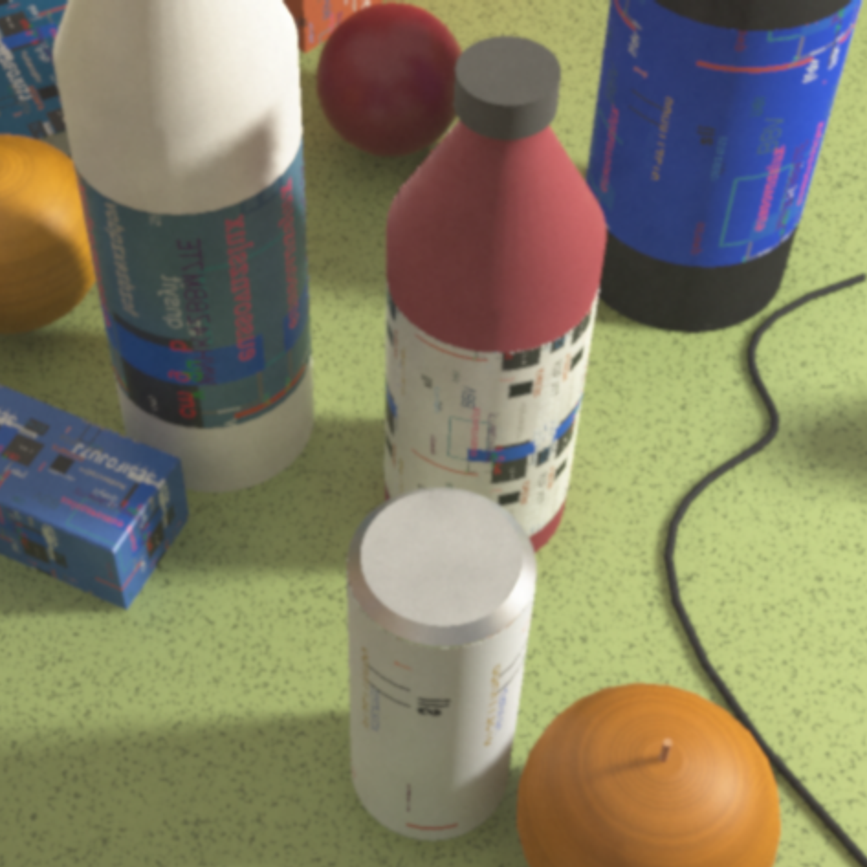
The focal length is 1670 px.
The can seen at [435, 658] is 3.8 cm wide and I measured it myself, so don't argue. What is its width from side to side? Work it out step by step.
Real span ≈ 3.8 cm (given)
Answer: 3.8 cm
